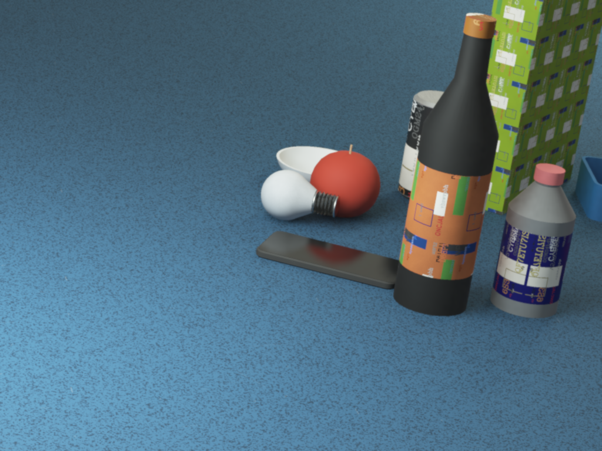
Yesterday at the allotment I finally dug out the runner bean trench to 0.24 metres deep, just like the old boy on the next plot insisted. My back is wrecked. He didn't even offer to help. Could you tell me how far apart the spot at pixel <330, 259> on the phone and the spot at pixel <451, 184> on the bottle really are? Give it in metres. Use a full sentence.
As the crow flies, the spot at pixel <330, 259> on the phone to the spot at pixel <451, 184> on the bottle is 0.19 metres.
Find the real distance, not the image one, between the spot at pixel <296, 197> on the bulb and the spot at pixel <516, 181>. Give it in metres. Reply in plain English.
Straight-line distance, the spot at pixel <296, 197> on the bulb to the spot at pixel <516, 181>: 0.31 metres.
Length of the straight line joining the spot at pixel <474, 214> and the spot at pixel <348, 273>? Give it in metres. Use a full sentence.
The direct distance between the spot at pixel <474, 214> and the spot at pixel <348, 273> works out to 0.16 metres.
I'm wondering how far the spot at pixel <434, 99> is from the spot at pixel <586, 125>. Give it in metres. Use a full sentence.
Measured point to point, the spot at pixel <586, 125> and the spot at pixel <434, 99> are 0.5 metres apart.
